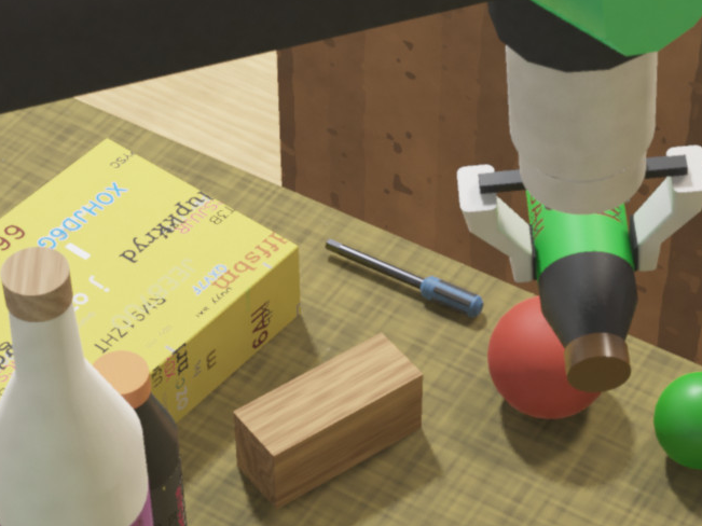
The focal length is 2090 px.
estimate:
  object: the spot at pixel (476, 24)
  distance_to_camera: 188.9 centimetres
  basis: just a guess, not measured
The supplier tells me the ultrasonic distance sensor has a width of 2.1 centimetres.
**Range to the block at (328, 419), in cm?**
118.3 centimetres

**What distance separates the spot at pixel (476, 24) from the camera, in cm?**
169.6 centimetres

